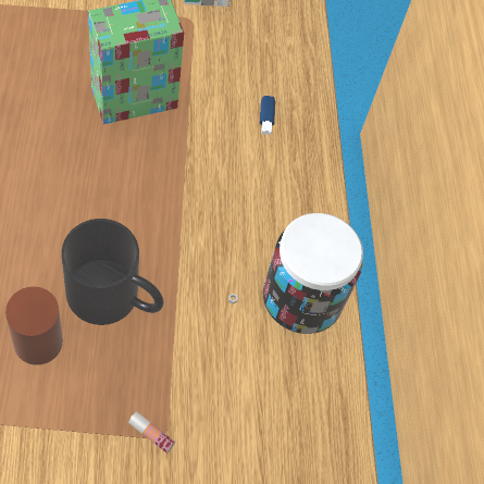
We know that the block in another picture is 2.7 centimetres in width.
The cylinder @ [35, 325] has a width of 5.1 centimetres.
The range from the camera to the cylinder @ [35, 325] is 93.5 centimetres.
